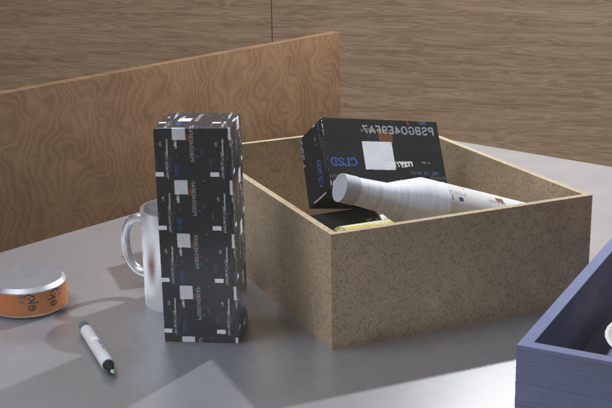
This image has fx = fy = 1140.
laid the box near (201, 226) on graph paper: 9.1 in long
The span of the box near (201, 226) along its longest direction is 9.1 in.
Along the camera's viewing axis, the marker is 44.3 in out.
